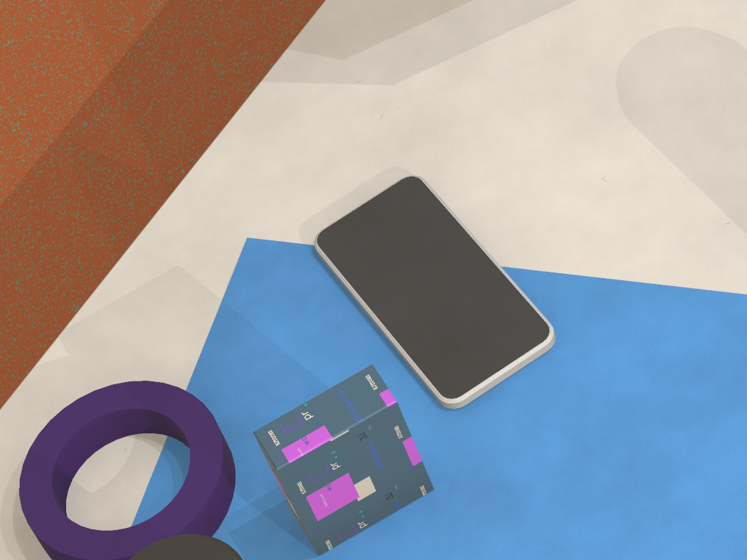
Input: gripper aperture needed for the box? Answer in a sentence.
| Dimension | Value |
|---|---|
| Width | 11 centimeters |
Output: Edge to edge, the box spans 11 centimeters.
